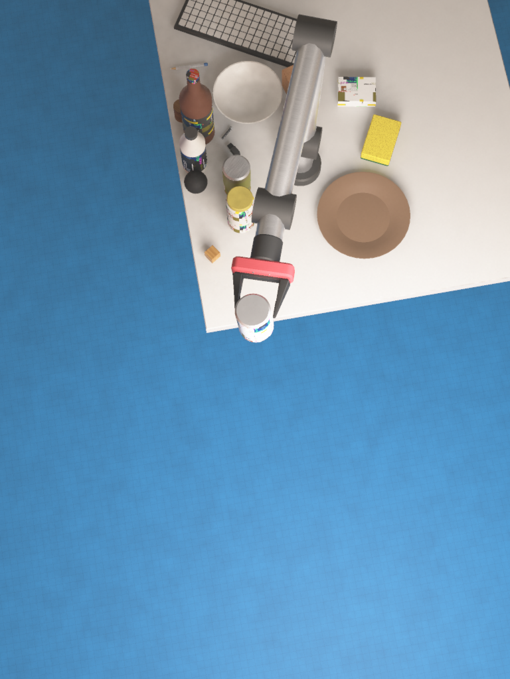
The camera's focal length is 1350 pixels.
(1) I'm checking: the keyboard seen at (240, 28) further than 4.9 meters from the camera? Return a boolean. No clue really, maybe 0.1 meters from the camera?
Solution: false
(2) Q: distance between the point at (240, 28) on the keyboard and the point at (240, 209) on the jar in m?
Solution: 0.56 meters
